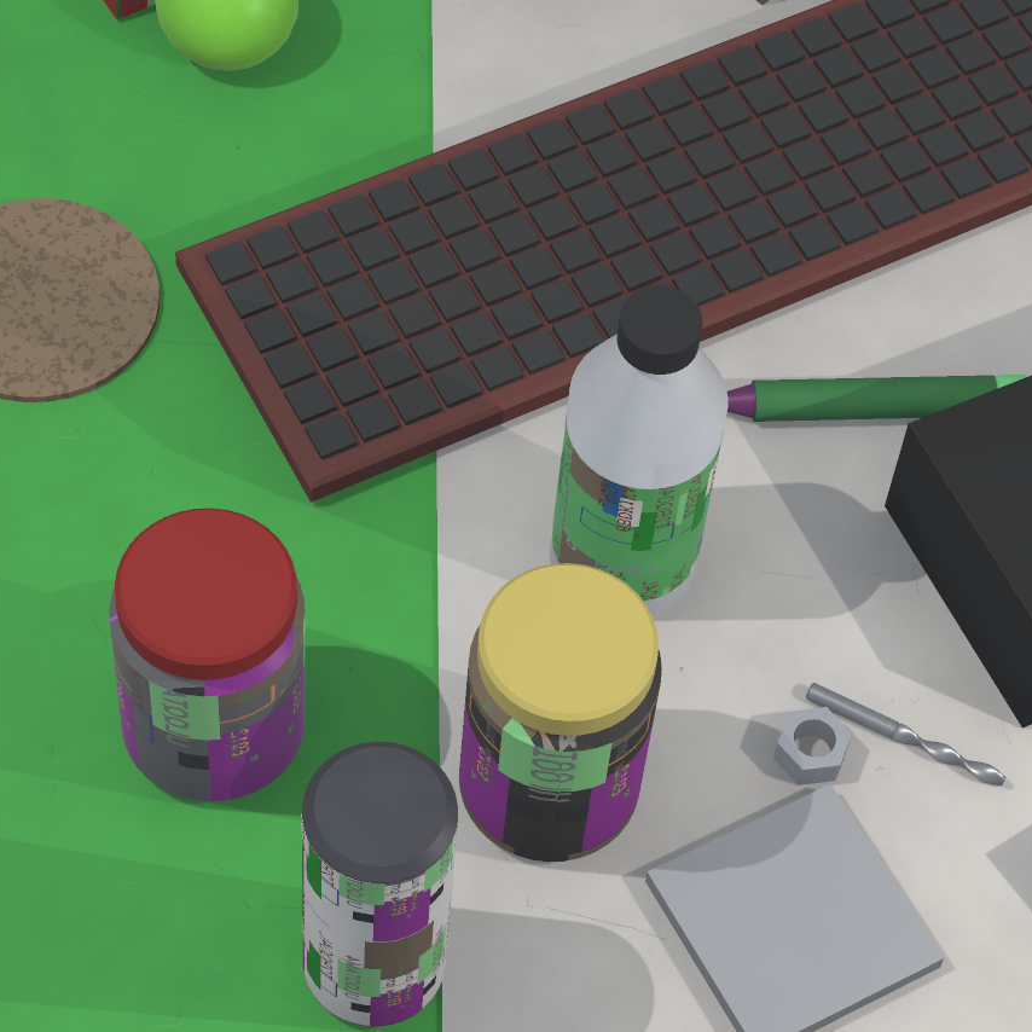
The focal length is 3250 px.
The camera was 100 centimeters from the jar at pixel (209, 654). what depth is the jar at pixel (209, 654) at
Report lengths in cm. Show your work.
Depth ~ 100.0 cm, as given
So the depth is 100.0 cm.
